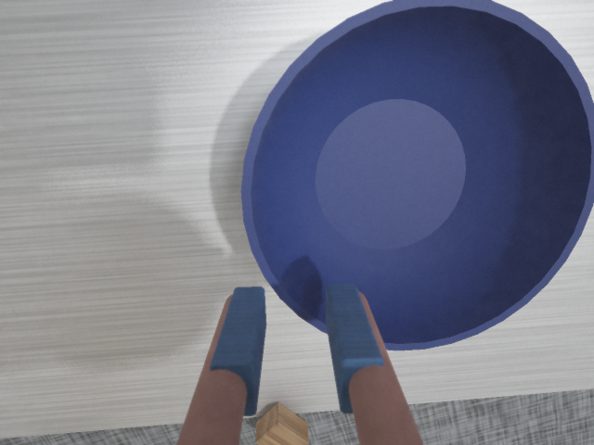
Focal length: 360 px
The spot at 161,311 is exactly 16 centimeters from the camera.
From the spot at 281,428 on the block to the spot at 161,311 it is 8 centimeters.
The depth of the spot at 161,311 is 16 centimeters.
